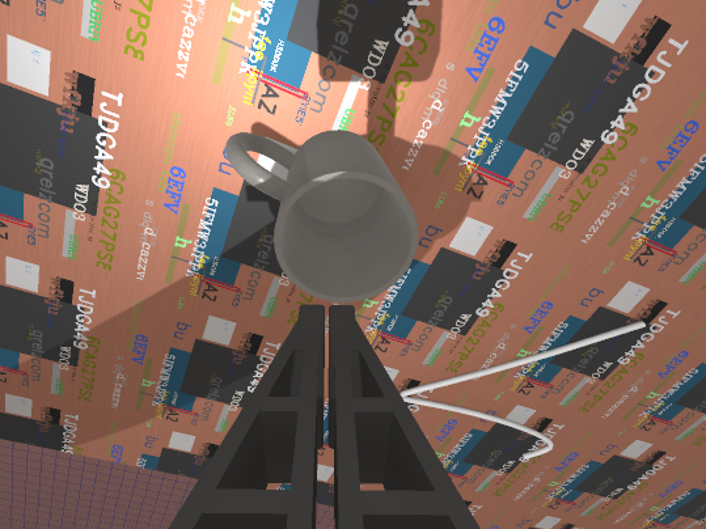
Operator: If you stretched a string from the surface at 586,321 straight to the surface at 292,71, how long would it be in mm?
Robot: About 312 millimetres.
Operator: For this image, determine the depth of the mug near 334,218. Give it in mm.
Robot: About 274 millimetres.
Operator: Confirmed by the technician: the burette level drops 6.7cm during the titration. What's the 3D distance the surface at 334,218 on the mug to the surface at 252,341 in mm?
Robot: About 135 millimetres.
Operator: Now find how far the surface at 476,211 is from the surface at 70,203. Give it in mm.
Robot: About 289 millimetres.
